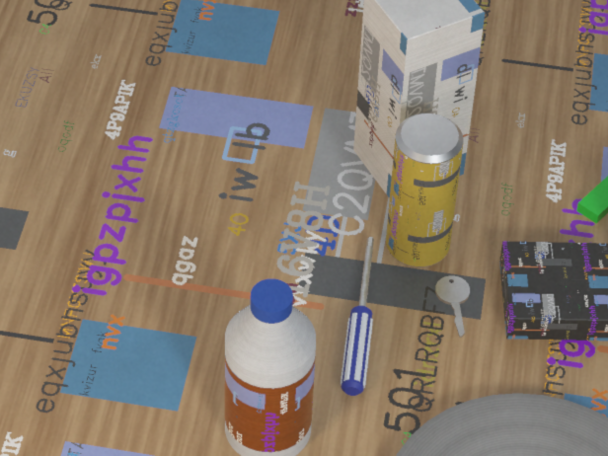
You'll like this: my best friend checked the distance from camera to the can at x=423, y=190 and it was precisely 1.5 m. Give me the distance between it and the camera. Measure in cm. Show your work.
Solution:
Distance ≈ 150.0 cm (your figure)
Answer: 150.0 cm
